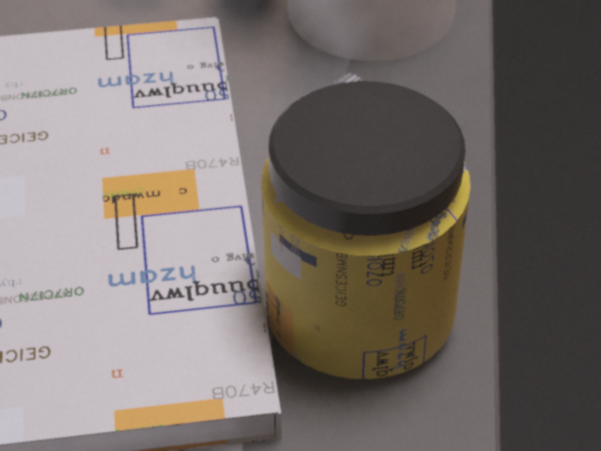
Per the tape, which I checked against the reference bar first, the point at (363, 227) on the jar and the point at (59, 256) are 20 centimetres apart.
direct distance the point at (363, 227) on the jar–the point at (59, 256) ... 20 centimetres.
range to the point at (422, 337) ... 69.2 centimetres.
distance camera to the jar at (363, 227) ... 62.8 centimetres.
